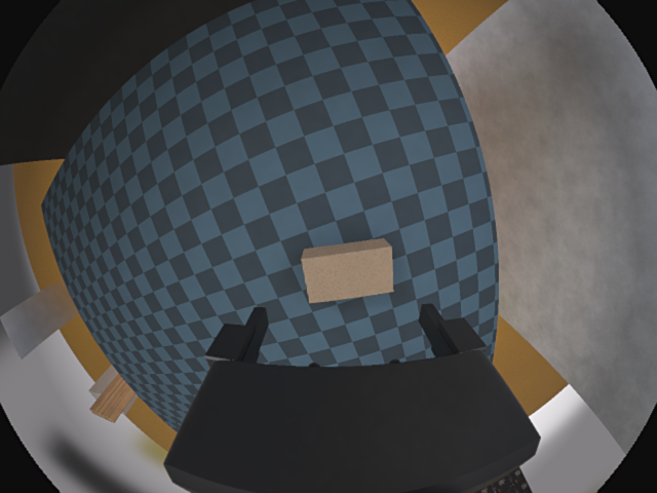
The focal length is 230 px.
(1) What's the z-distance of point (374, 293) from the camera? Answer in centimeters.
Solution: 22.7 centimeters
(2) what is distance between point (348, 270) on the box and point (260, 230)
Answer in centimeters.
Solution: 10.6 centimeters
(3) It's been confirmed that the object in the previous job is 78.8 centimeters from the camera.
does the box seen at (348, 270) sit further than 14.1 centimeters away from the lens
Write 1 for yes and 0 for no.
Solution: 1
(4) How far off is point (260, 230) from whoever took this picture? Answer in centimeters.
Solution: 24.3 centimeters
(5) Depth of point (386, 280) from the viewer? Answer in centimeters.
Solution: 22.3 centimeters
